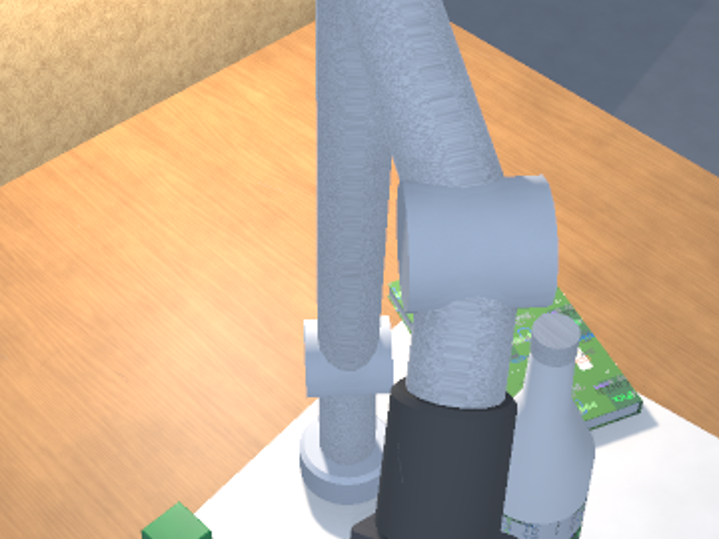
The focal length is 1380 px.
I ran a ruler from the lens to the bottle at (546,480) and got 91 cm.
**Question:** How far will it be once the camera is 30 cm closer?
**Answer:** 61 cm

